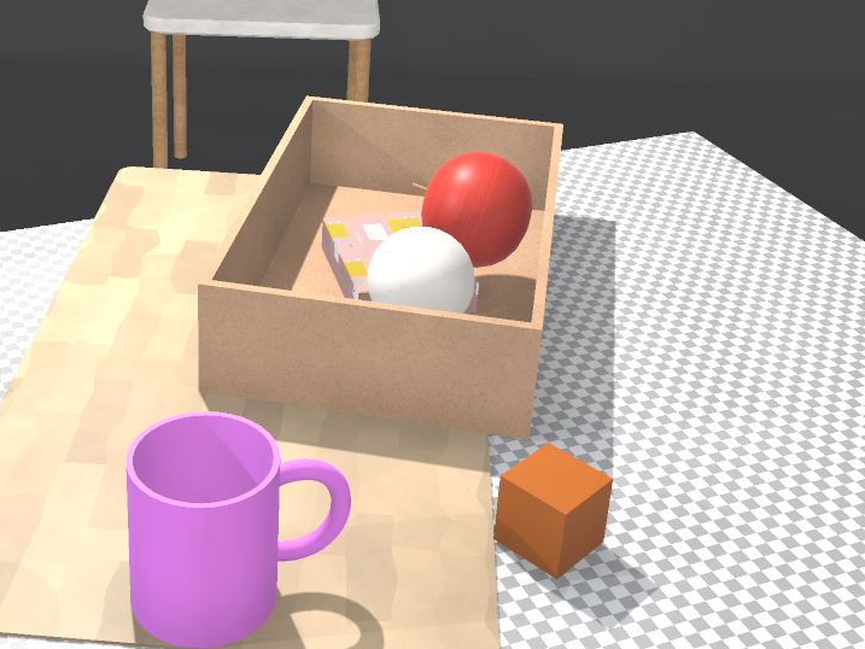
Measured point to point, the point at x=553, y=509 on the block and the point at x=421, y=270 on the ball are 18.3 cm apart.
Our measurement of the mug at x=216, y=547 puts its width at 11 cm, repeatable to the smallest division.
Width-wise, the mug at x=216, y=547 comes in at 11 cm.
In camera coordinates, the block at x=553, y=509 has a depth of 69 cm.
